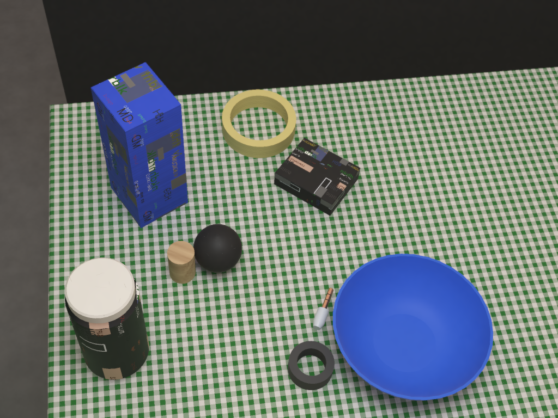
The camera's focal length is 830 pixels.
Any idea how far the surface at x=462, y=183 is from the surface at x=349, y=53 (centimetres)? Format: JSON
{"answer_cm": 41.1}
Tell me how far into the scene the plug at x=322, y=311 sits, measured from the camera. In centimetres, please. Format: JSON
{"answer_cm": 94.7}
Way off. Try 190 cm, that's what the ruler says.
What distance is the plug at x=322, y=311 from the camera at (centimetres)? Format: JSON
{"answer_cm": 190}
